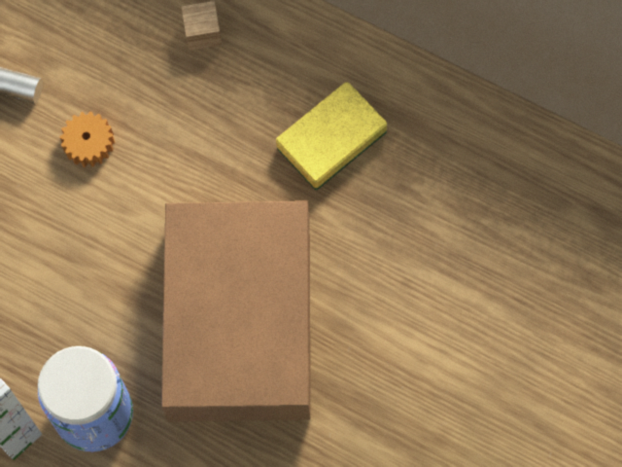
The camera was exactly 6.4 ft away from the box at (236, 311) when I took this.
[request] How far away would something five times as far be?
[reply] 32 ft
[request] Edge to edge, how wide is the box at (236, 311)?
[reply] 0.5 ft
